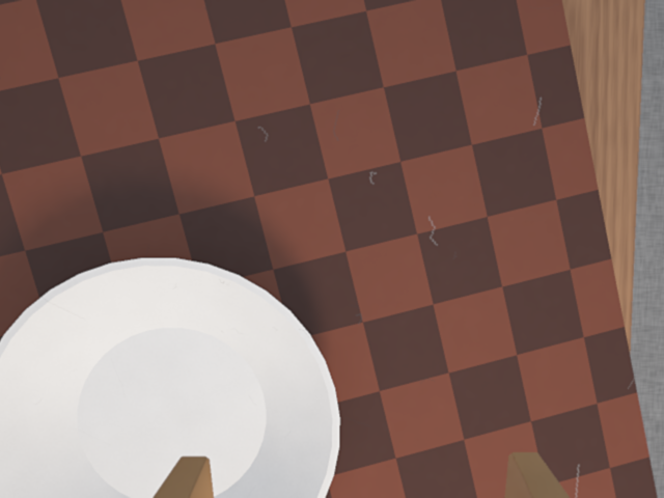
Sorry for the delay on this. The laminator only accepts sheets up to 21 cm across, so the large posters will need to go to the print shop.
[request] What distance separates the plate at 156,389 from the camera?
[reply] 23.8 cm
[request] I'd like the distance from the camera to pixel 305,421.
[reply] 23.1 cm
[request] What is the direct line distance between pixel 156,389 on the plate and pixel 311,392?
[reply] 6.8 cm
